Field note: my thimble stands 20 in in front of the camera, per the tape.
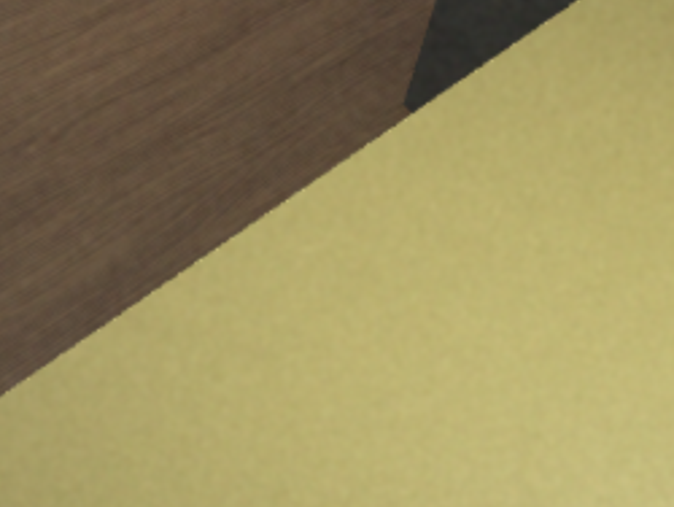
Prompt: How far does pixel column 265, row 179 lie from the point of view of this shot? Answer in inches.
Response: The z-distance from the camera to pixel column 265, row 179 is 52.3 in.

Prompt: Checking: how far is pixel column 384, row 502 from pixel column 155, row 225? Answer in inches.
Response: From pixel column 384, row 502 to pixel column 155, row 225 it is 38.5 in.

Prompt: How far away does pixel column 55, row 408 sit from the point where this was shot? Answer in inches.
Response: The distance between the lens and pixel column 55, row 408 is 16.6 in.

